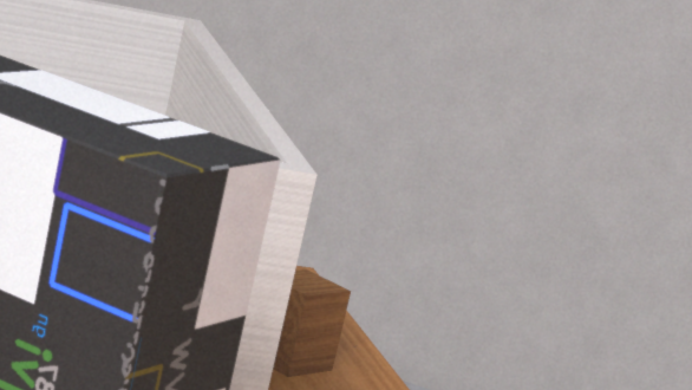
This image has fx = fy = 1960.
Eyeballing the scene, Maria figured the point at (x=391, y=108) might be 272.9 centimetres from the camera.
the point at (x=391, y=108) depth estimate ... 374.2 centimetres
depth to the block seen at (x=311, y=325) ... 105.7 centimetres
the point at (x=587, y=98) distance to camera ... 360.8 centimetres
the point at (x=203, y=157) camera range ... 58 centimetres
